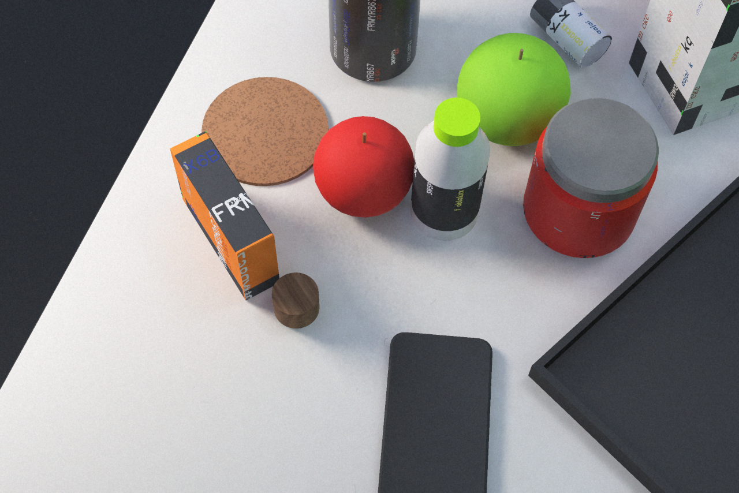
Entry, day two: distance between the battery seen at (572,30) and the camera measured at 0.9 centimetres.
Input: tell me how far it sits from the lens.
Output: Roughly 93.1 centimetres. The 0.9 centimetres figure must have the wrong number or unit.
